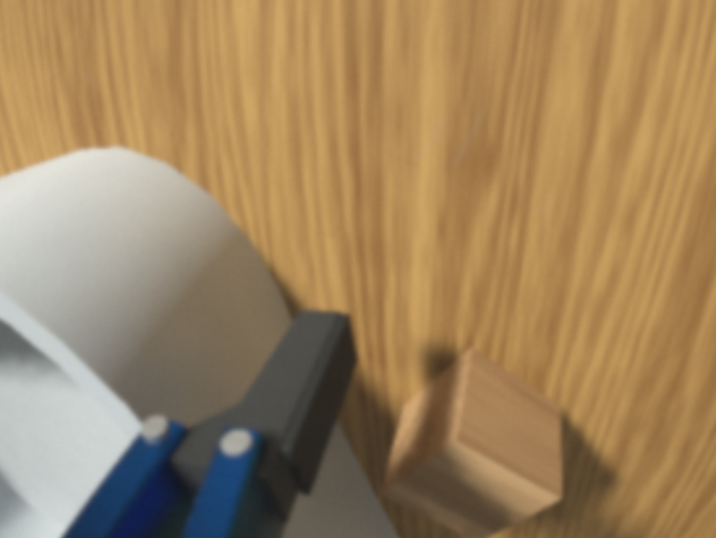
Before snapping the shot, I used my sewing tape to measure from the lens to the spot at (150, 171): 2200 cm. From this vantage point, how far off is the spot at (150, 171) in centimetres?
I think there's been a mix-up: it looks like 12.7 cm, not 2200 cm.
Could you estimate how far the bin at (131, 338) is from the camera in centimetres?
Around 9.9 cm.
